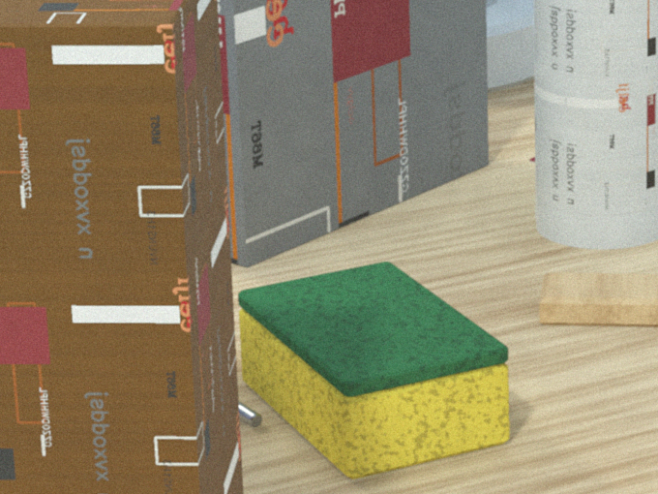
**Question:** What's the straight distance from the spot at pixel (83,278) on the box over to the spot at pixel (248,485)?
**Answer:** Roughly 19.2 centimeters in a straight line.

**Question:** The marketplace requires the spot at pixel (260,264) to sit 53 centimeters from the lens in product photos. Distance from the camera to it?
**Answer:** The spot at pixel (260,264) sits about 104.5 centimeters away.

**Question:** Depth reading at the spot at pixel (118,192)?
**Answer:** 66.6 centimeters.

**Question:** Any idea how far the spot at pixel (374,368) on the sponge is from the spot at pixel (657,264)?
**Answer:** roughly 22.1 centimeters

